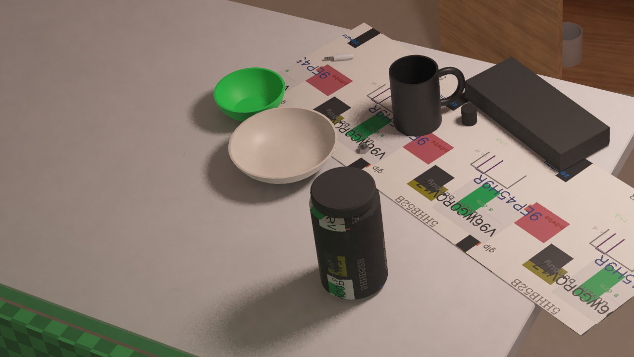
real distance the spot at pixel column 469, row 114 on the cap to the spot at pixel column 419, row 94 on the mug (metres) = 0.08
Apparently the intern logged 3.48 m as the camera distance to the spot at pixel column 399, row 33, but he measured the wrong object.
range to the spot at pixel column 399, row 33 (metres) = 3.46
